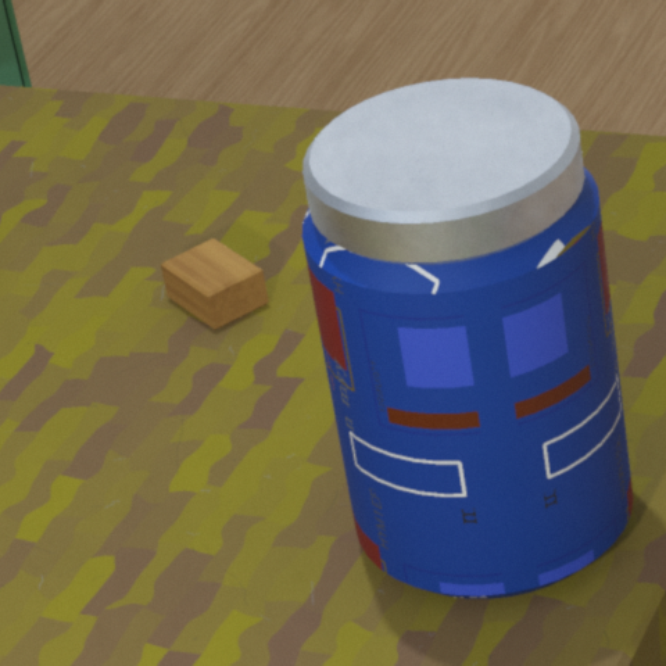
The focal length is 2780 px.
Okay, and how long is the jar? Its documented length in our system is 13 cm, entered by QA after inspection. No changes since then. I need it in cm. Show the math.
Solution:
Physical size = 13.0 cm (from the question)
Answer: 13.0 cm
